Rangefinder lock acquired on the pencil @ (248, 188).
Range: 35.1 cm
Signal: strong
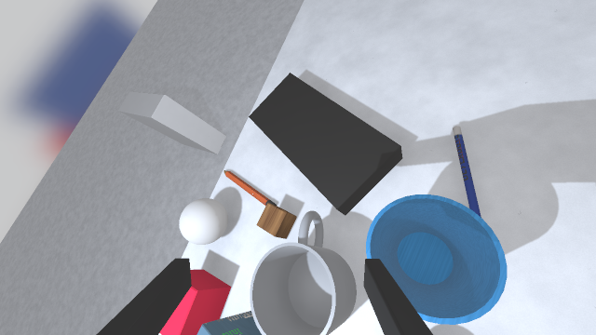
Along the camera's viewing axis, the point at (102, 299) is 172 cm out.
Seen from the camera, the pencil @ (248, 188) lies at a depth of 35.1 cm.
